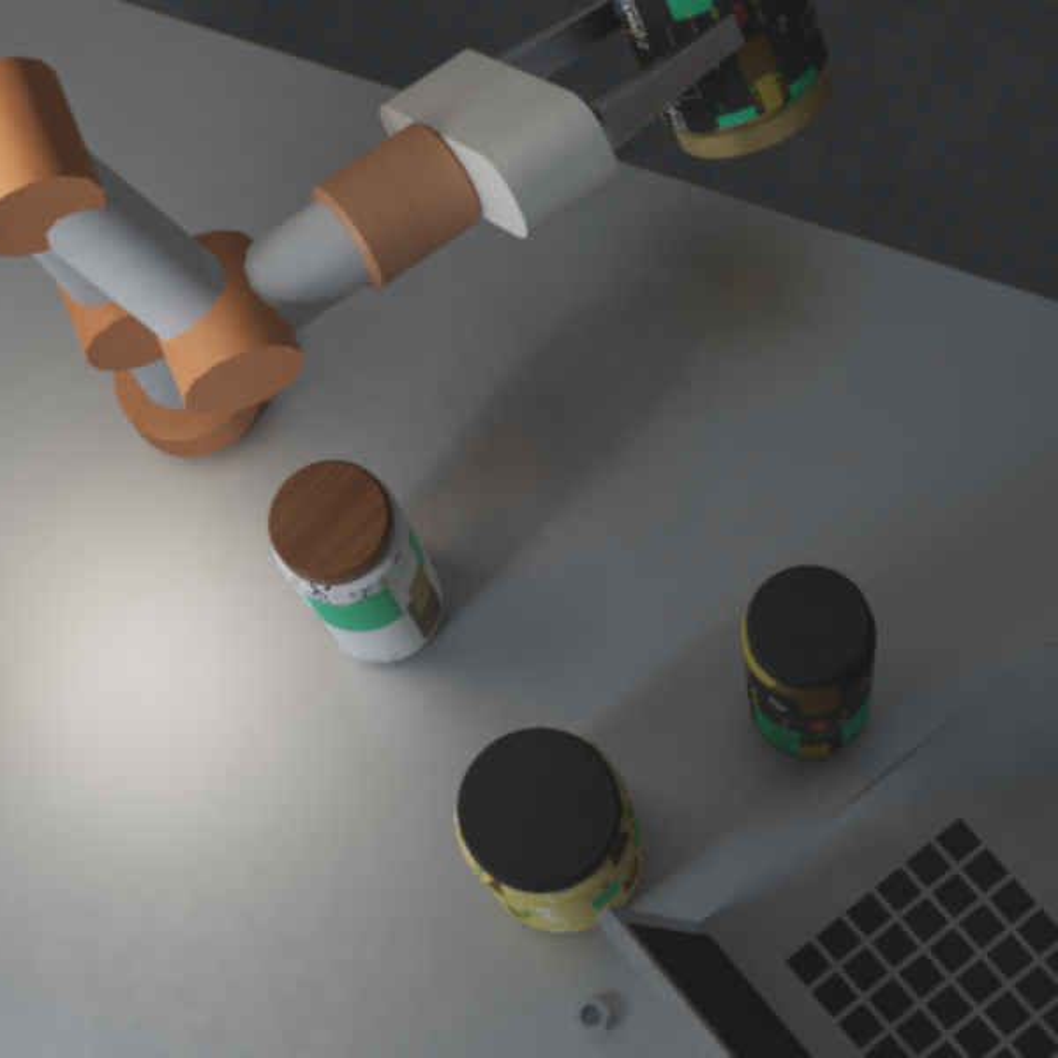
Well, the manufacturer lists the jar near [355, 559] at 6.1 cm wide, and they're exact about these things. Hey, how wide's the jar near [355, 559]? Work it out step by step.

True span ≈ 6.1 cm (your figure)
So the width is 6.1 cm.
